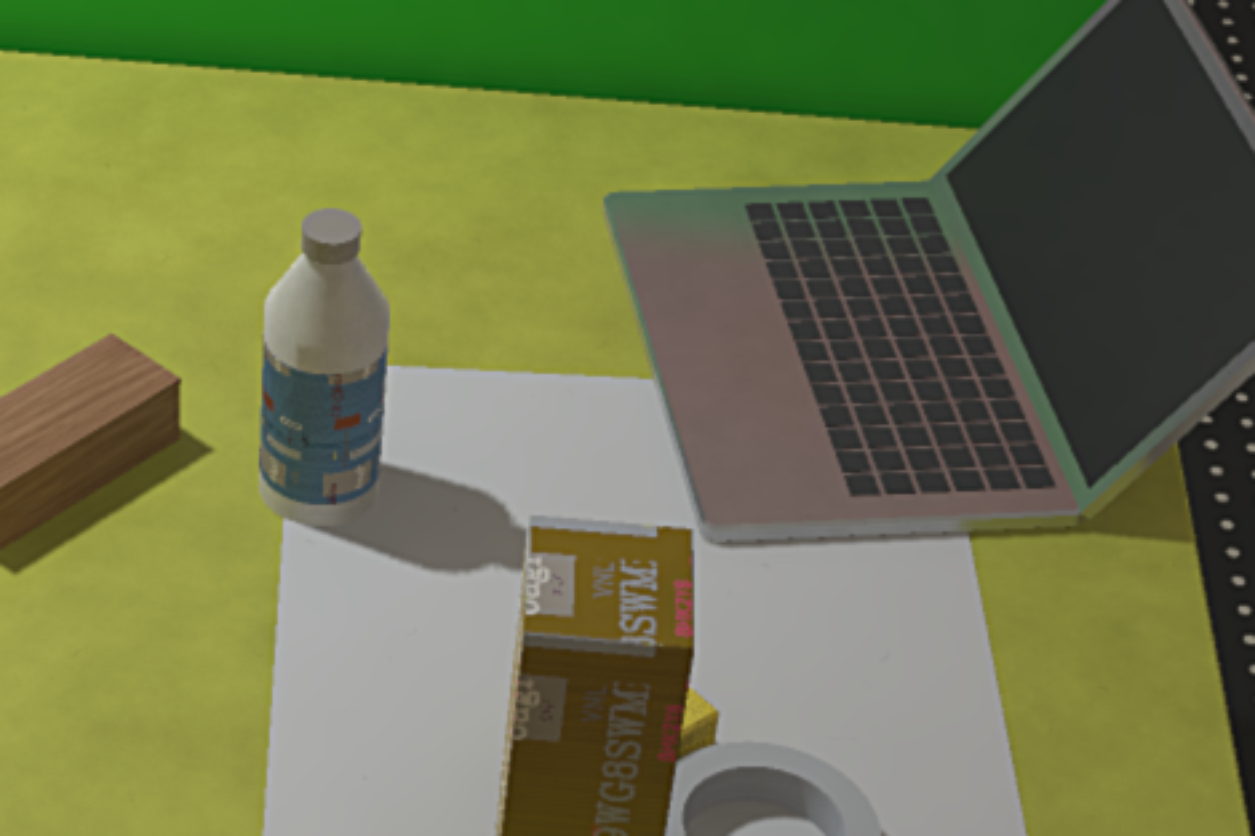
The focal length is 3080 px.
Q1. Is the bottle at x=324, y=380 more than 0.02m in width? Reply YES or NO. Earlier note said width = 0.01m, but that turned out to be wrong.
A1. YES

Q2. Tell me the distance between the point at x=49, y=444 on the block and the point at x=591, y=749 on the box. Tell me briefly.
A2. Around 0.42m.

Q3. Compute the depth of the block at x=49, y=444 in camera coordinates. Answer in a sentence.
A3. Its depth is about 1.61m.

